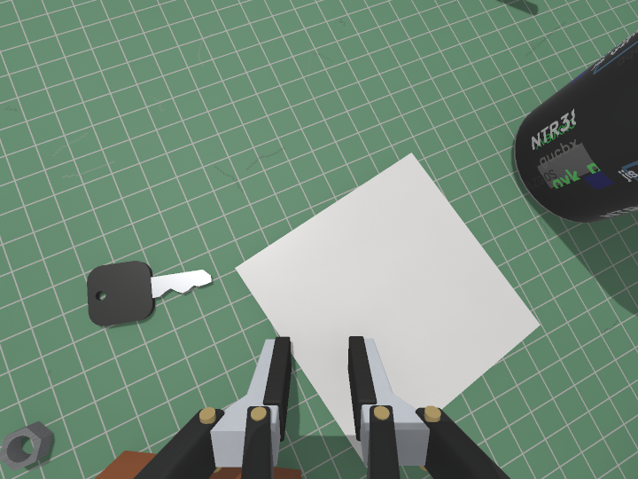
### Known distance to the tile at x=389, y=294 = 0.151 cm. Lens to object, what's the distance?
That 0.151 cm doesn't fit this picture. I'd estimate 0.151 m.

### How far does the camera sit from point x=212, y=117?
around 0.161 m

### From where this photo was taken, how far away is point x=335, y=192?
around 0.161 m

